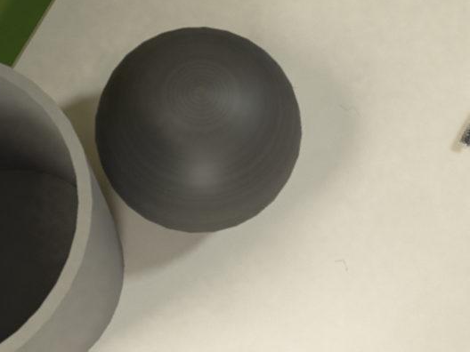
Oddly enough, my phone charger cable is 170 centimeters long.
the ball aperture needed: 6.3 centimeters
